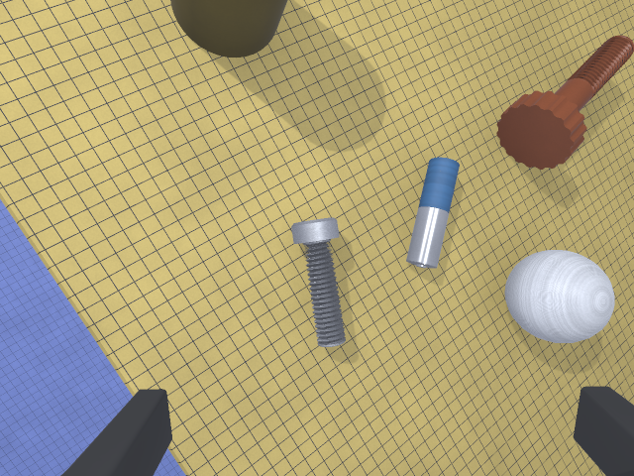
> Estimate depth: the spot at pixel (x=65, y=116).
7.1 in.
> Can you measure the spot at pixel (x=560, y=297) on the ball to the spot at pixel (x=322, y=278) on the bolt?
5.2 in.
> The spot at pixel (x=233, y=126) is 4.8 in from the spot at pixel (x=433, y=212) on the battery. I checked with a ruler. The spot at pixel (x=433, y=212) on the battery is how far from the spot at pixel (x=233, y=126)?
4.8 in.
